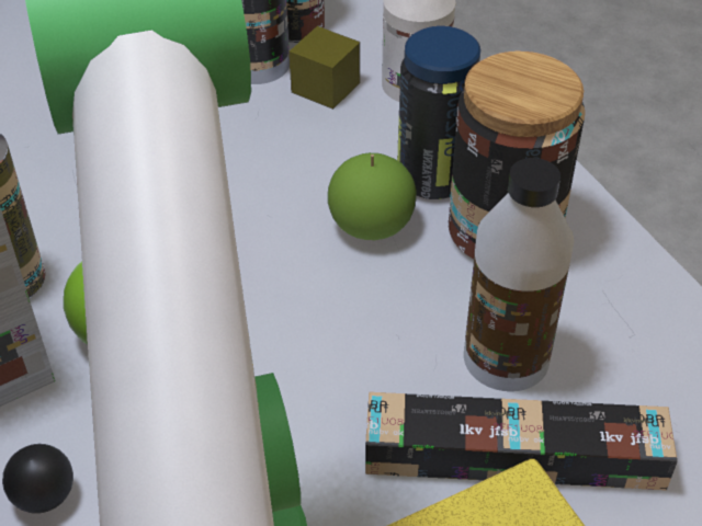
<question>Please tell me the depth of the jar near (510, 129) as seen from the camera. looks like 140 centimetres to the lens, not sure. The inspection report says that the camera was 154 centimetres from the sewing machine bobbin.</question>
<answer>75 centimetres</answer>
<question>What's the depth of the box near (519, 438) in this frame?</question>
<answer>70 centimetres</answer>
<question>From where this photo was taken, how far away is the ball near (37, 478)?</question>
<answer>67 centimetres</answer>
